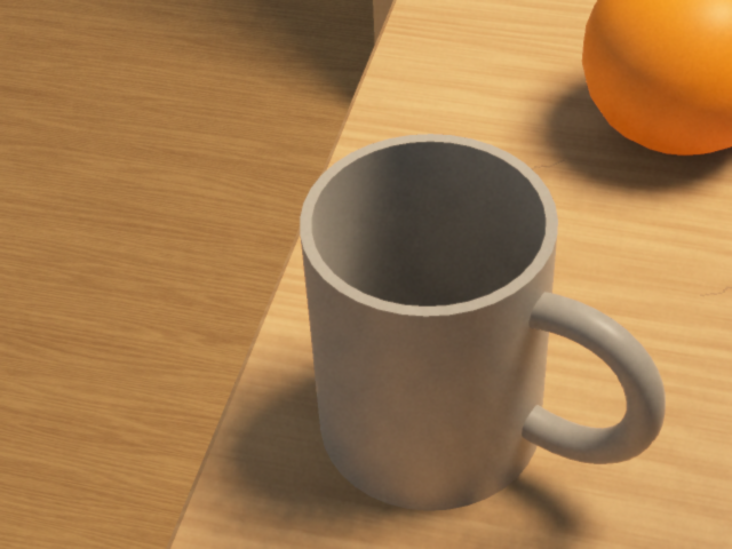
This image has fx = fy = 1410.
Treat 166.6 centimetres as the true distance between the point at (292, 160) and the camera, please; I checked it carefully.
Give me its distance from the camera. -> 166.6 centimetres
